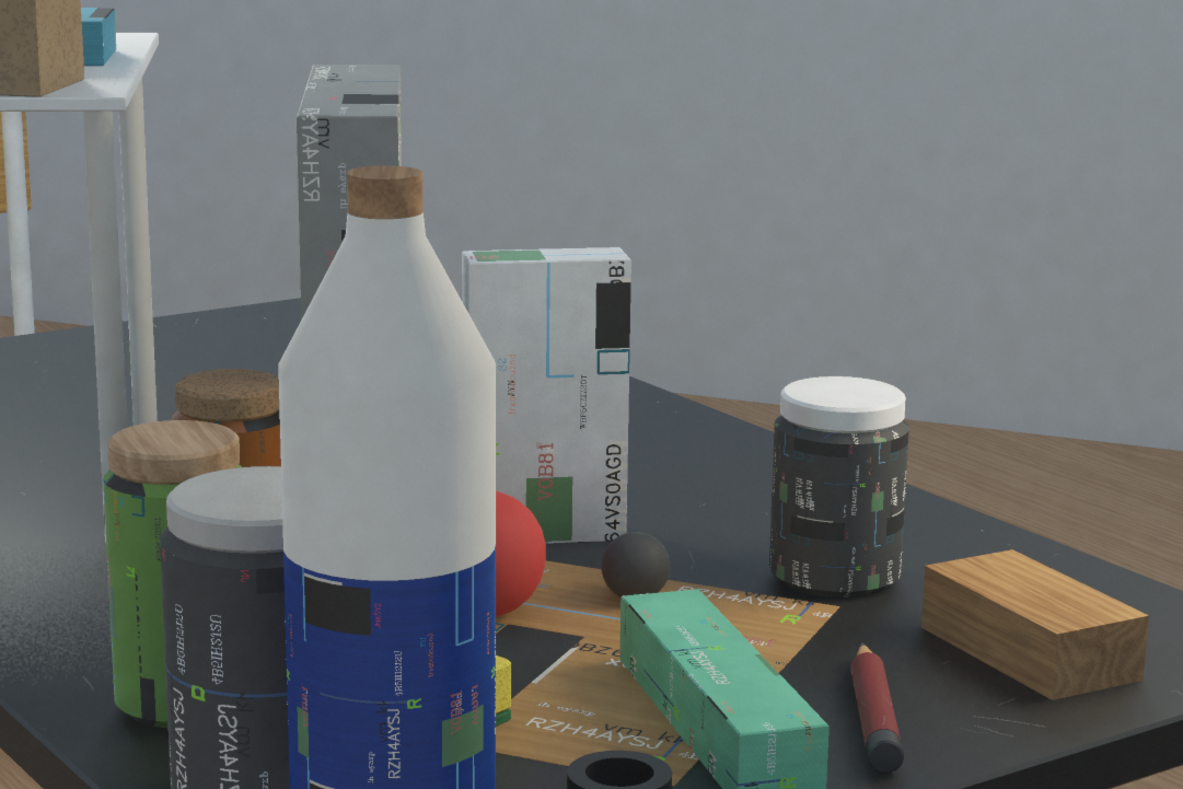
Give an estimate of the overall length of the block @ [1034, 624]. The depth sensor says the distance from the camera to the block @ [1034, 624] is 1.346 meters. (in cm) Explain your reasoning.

Distance from the camera = 134.6 cm (as stated)
Opposite edges: (925, 573), (1143, 678)
Size in the image = √((1143 - 925)² + (678 - 573)²) = 242 px
Focal length ≈ 2360 px
Real size = distance from the camera × size in the image / focal length = 134.6 × 242 / 2360 = 13.8 cm
